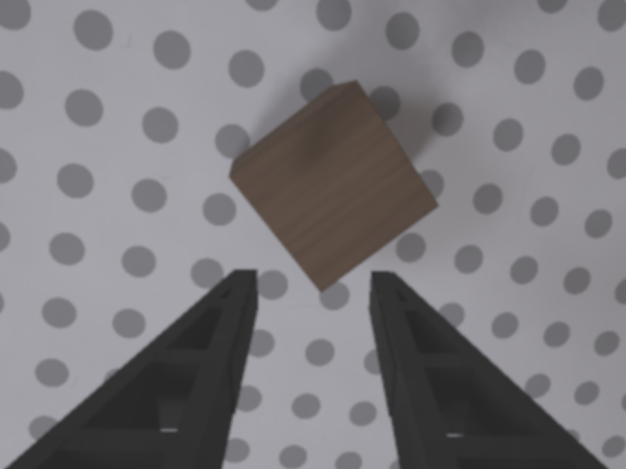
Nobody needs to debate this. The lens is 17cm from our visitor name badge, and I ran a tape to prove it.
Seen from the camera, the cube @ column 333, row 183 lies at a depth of 14cm.
